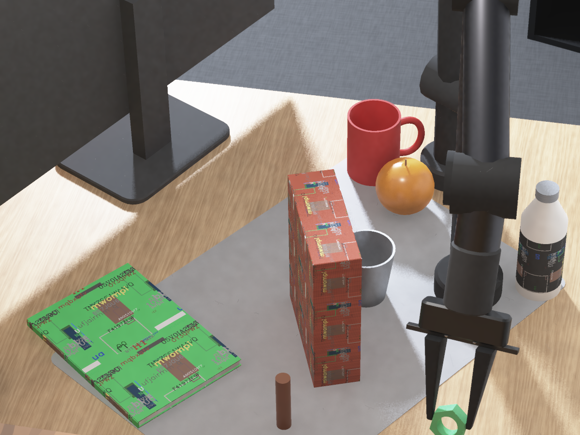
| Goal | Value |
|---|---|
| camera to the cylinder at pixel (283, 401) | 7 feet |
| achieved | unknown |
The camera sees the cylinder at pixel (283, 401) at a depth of 7.5 feet.
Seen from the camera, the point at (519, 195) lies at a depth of 8.6 feet.
